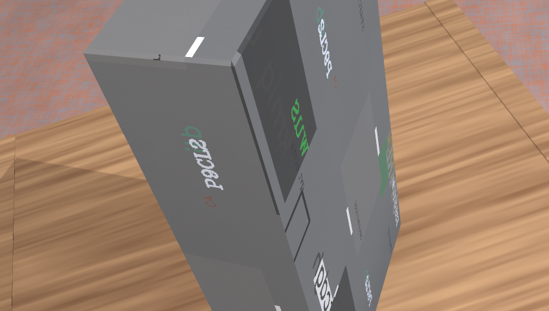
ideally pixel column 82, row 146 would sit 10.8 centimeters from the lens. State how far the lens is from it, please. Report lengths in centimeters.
About 39.7 centimeters from the camera.

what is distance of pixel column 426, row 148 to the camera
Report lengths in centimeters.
Maybe 34.5 centimeters.

